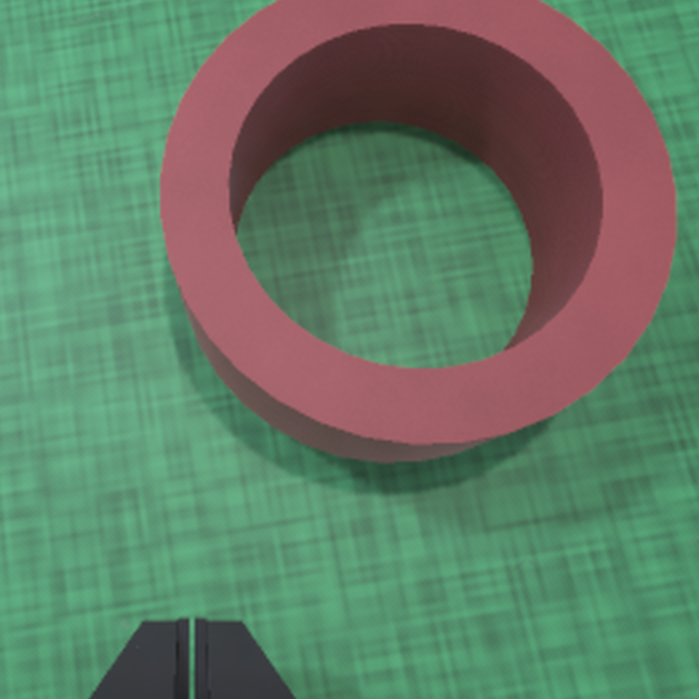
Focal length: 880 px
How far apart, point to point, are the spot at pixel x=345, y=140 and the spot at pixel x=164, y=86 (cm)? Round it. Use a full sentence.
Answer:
The direct distance between the spot at pixel x=345, y=140 and the spot at pixel x=164, y=86 works out to 5 cm.
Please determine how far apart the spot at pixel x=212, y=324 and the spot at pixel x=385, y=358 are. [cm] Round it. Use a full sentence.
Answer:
In the real scene, the spot at pixel x=212, y=324 and the spot at pixel x=385, y=358 are separated by 6 cm, point to point.
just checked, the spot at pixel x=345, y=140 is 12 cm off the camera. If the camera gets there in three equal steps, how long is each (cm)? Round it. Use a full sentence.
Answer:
Going by the figure you gave, it's 4 cm.
